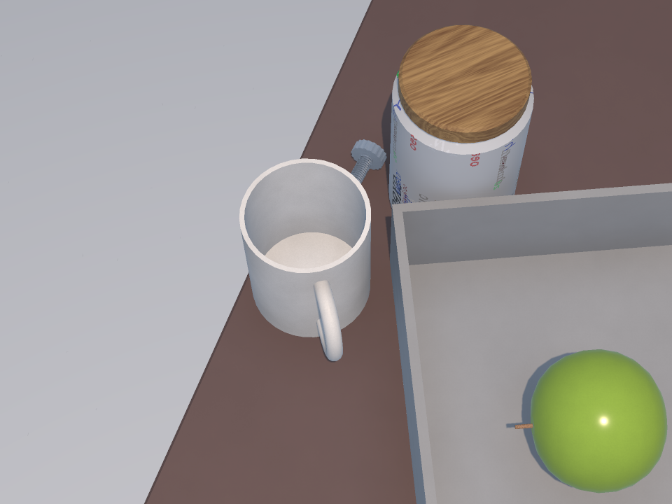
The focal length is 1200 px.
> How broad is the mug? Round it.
Around 8 centimeters across.
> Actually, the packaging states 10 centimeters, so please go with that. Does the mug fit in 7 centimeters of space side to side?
No
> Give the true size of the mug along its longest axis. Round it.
15 centimeters.
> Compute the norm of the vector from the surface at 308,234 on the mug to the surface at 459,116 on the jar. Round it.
It comes to 21 centimeters.
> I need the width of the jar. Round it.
11 centimeters wide.
